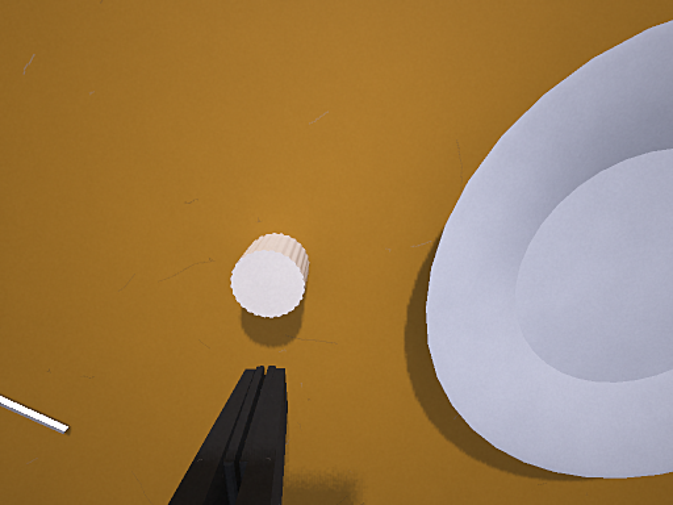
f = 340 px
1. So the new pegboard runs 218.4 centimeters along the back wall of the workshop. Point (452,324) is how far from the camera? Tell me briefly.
The z-distance from the camera to point (452,324) is 10.7 centimeters.
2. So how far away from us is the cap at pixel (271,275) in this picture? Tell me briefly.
Along the camera's viewing axis, the cap at pixel (271,275) is 9.9 centimeters out.
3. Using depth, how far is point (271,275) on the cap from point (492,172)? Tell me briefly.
Point (271,275) on the cap and point (492,172) are 6.6 centimeters apart.
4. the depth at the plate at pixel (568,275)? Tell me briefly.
The range from the camera to the plate at pixel (568,275) is 11.3 centimeters.
